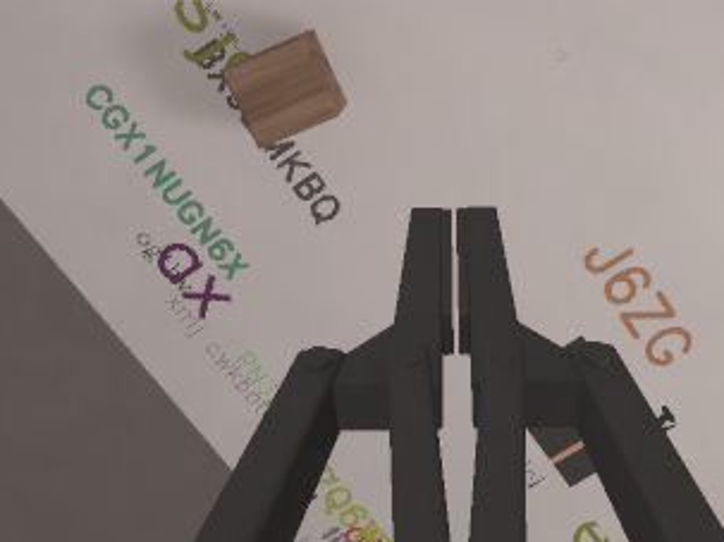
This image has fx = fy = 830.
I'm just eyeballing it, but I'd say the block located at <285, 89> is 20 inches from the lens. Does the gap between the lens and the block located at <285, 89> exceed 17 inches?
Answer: No.
